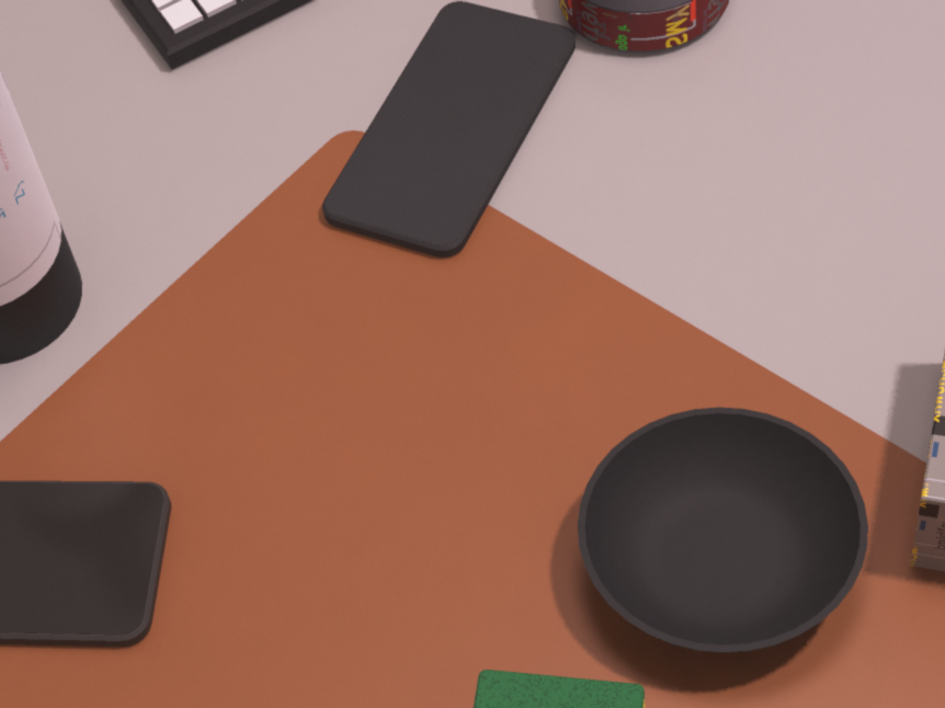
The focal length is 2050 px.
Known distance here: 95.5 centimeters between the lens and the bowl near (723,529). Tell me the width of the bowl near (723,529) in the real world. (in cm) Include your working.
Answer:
Depth = 95.5 cm (your figure)
Edges: (578, 529), (867, 529)
Span in pixels = 867 - 578 = 289 px
Actual span = depth × span in pixels / focal length = 95.5 × 289 / 2050 = 13.5 cm
